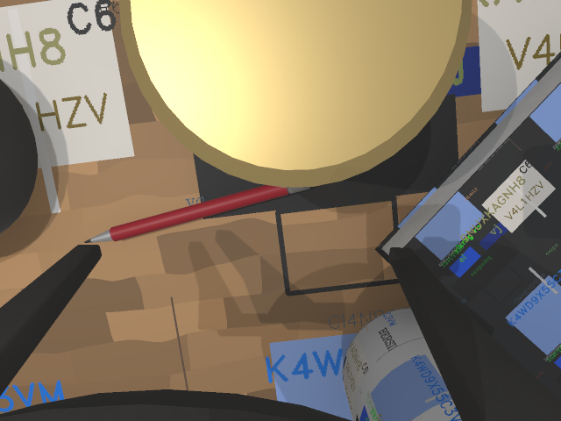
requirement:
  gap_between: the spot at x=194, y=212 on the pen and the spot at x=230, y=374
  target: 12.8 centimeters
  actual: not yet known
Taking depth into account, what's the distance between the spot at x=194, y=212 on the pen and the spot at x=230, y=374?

9.5 centimeters

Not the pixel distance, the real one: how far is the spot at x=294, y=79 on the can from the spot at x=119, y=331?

18.2 centimeters

